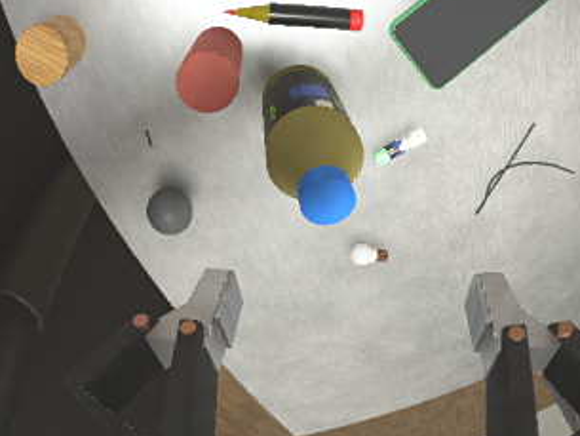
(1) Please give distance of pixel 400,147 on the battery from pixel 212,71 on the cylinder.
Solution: 18.8 centimeters.
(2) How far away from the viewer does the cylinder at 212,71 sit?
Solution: 22.6 centimeters.
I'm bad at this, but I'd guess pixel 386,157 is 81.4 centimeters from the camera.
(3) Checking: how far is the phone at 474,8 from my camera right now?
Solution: 27.1 centimeters.
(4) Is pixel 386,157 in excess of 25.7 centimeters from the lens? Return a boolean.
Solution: True
